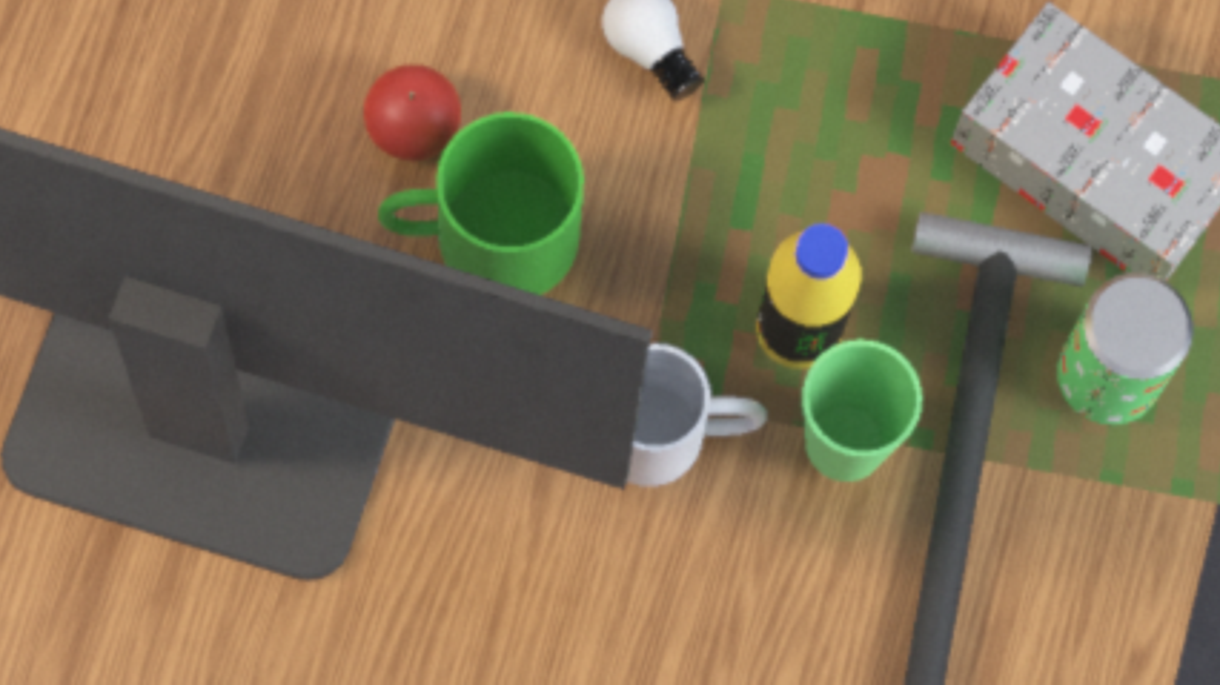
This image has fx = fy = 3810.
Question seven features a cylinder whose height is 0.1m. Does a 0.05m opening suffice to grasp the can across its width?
no

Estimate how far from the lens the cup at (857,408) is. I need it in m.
2.37m

